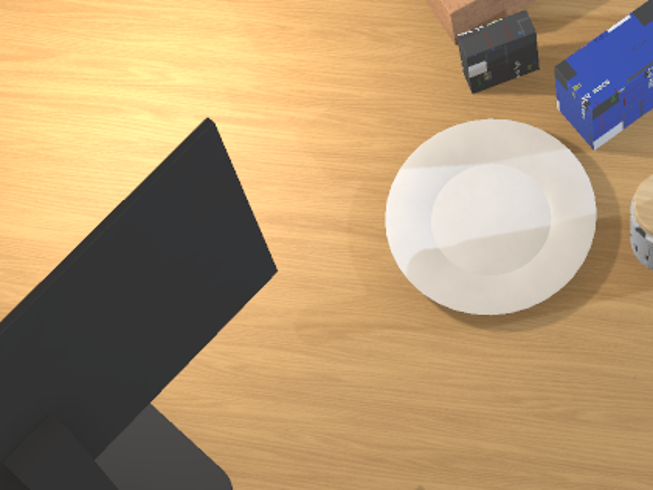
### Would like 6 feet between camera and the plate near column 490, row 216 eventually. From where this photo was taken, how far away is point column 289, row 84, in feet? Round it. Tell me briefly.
The range from the camera to point column 289, row 84 is 7 feet.

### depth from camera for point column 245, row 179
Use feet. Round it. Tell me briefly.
Point column 245, row 179 sits 7 feet from the camera.

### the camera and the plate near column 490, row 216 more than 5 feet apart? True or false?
True.

